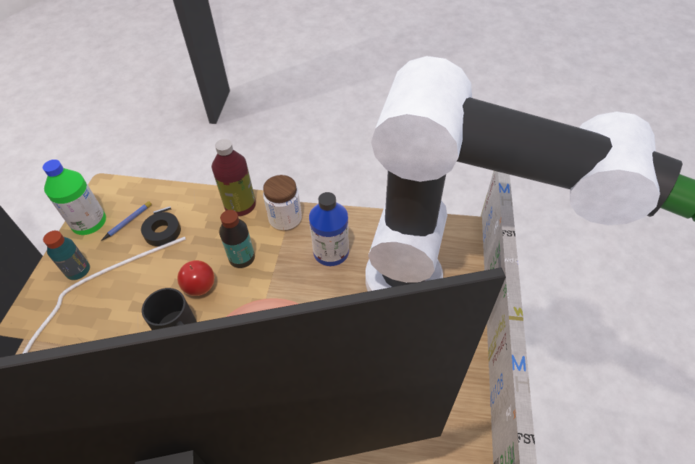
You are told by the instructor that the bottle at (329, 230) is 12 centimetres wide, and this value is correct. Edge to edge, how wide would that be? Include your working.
Actual size = 12.0 cm (given)
So the width is 12.0 cm.
